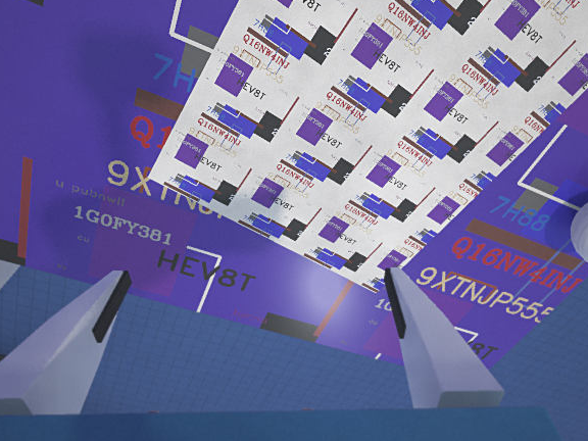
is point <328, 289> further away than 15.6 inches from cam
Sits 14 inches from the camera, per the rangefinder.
No
